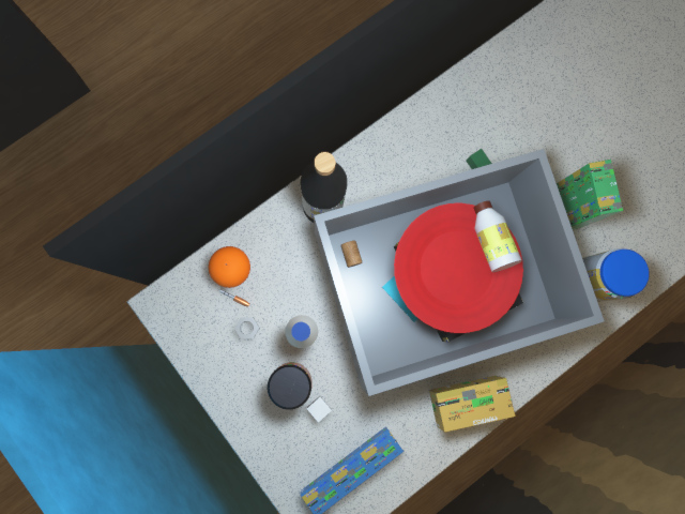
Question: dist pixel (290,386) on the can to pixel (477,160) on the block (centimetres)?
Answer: 54.1cm

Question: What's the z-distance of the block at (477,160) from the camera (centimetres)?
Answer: 118.5cm

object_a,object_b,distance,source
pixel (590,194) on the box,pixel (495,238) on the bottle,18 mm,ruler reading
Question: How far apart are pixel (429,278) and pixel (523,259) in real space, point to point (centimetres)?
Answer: 22.3cm

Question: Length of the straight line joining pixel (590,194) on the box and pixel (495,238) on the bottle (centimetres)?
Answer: It looks closer to 18.3cm, so I'd double-check that 18 mm.

